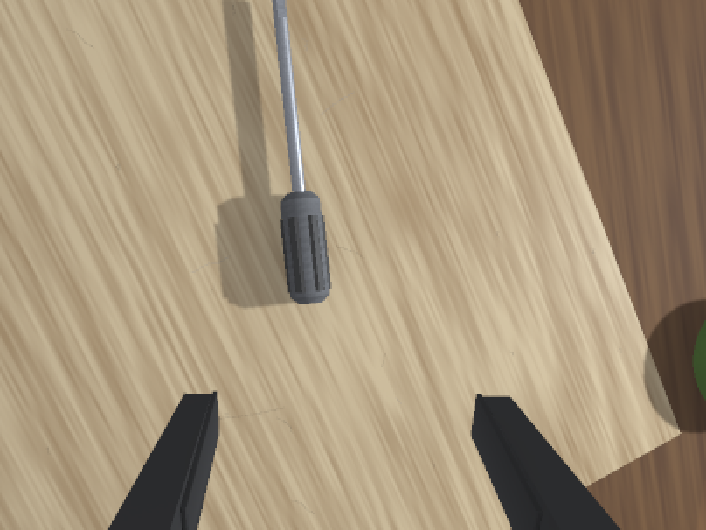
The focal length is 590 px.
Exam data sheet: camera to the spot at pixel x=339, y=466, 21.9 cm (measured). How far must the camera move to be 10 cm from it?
11.9 cm
